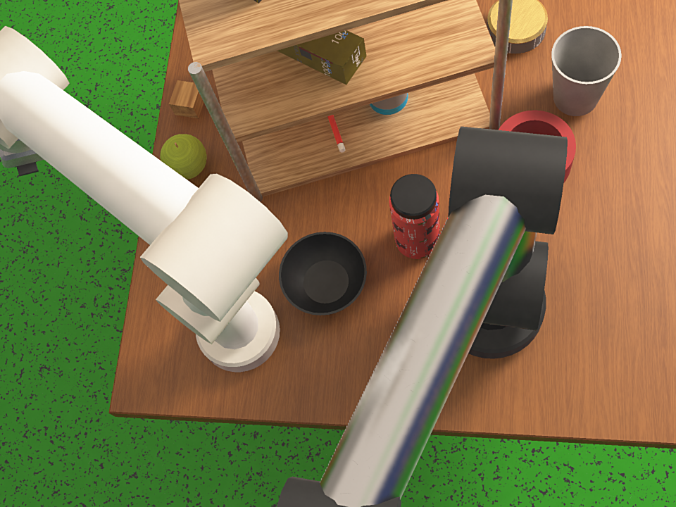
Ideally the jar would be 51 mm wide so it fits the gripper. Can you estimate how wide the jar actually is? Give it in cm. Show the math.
Depth ≈ 108.4 cm
Endpoints: (392, 217), (439, 215)
Size in pixels = √((439 − 392)² + (217 − 215)²) = 47 px
Focal length ≈ 890 px
Real size = depth × size in pixels / focal length = 108.4 × 47 / 890 = 5.7 cm
